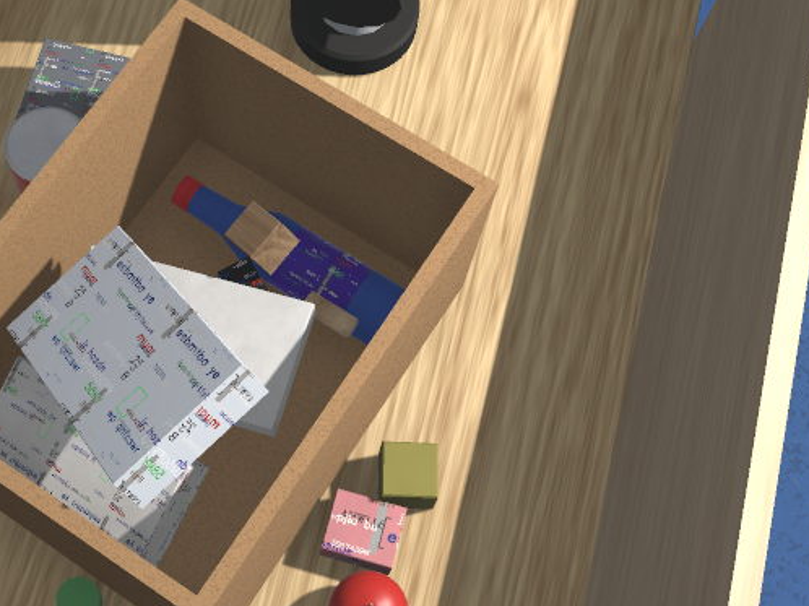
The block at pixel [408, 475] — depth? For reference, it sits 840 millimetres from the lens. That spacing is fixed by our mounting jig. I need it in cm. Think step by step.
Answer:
Depth ≈ 84.0 cm (as stated)
So the depth is 84.0 cm.
